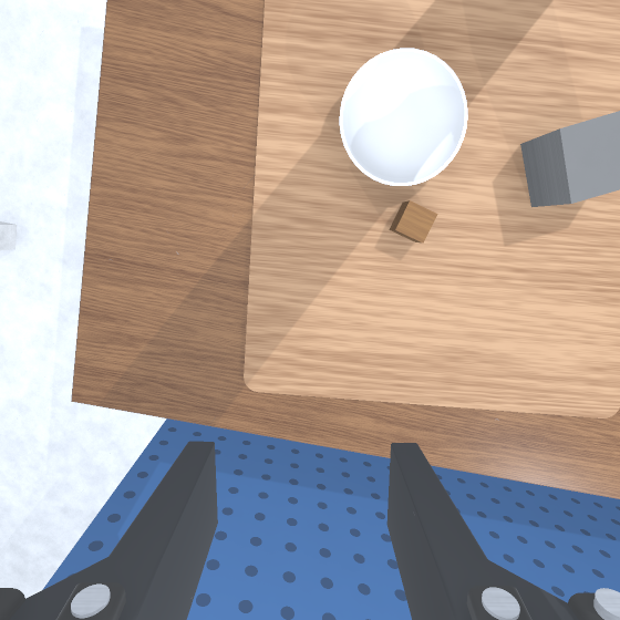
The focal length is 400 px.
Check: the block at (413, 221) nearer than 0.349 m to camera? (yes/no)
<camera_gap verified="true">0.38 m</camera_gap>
No.

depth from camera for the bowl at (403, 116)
0.385 m.

